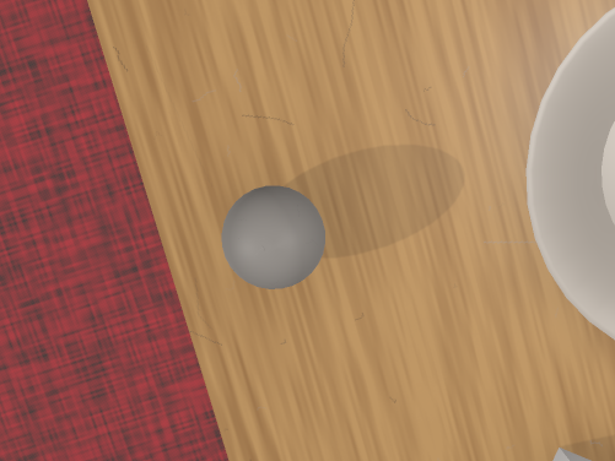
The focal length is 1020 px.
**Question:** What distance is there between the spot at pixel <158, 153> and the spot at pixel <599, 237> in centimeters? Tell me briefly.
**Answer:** About 19 centimetres, straight-line.

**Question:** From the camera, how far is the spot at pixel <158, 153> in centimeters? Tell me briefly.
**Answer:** 43 centimetres from the camera.

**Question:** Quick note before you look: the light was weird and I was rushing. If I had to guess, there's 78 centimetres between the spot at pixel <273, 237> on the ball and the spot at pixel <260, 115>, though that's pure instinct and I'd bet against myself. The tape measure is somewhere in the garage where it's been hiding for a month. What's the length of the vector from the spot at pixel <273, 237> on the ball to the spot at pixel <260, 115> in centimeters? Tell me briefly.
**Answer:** About 6 centimetres, straight-line.

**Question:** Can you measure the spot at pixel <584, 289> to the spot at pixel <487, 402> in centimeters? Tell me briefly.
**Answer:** Somewhere around 7 centimetres.

